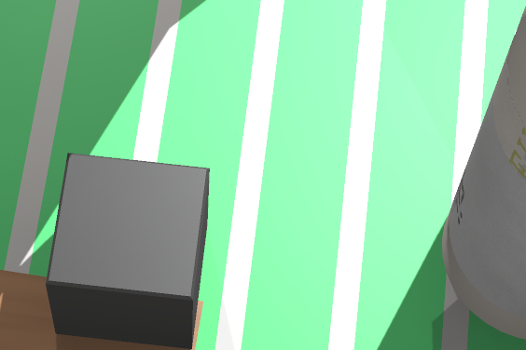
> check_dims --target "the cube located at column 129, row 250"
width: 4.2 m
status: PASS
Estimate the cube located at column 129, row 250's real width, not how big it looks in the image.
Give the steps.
4.2 m can't be right, so I'll go by the picture.
Depth ≈ 44.4 cm
Endpoints: (52, 241), (202, 258)
Size in pixels = sqrt((202 - 52)^2 + (258 - 241)^2) = 151 px
Focal length ≈ 1590 px
True size = depth * size in pixels / focal length = 44.4 * 151 / 1590 = 4.2 cm
